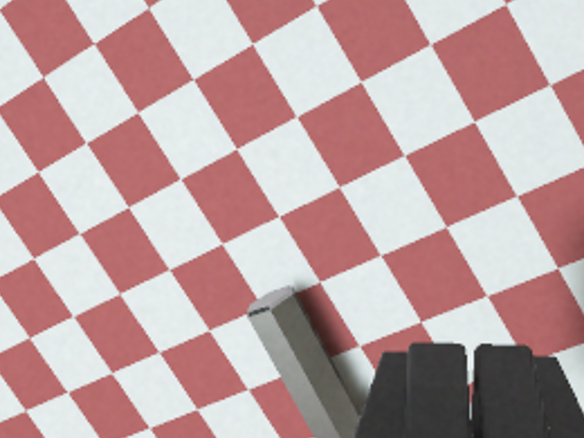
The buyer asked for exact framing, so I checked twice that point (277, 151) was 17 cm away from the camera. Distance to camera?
17 cm
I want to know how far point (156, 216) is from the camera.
18.6 cm
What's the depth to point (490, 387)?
11.3 cm
